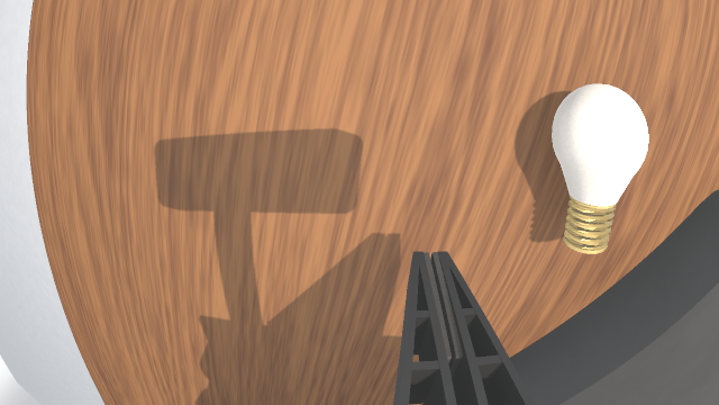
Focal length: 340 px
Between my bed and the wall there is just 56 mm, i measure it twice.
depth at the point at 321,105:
111 mm.
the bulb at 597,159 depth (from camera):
77 mm.
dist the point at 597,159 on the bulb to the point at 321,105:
86 mm.
